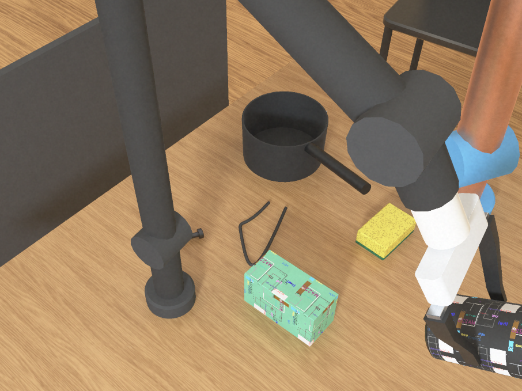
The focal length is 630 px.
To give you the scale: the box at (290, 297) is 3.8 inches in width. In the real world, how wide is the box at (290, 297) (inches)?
3.8 inches
